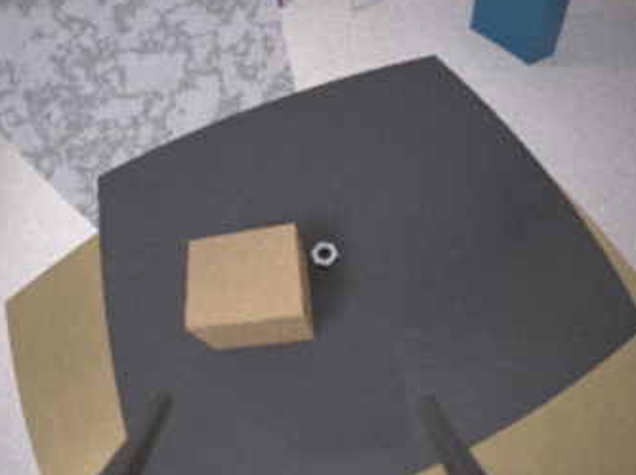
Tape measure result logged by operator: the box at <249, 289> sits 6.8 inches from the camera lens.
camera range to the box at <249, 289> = 6.8 inches
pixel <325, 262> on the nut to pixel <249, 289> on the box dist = 2.3 inches
